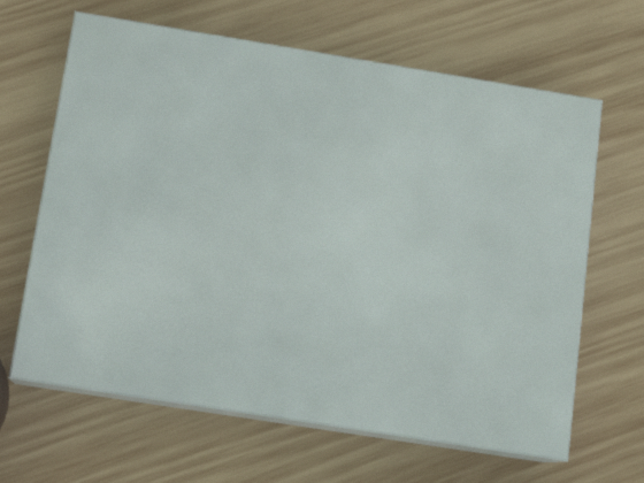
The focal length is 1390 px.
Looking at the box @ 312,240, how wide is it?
Probably around 143 mm.
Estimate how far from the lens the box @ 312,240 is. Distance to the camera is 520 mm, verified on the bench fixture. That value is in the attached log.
The camera is 520 mm from the box @ 312,240.
